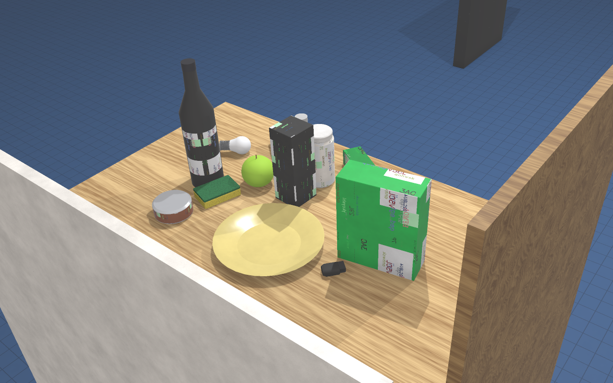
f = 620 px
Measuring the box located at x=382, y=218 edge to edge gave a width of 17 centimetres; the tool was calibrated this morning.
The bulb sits 154 centimetres from the camera.
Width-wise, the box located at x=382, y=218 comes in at 17 centimetres.
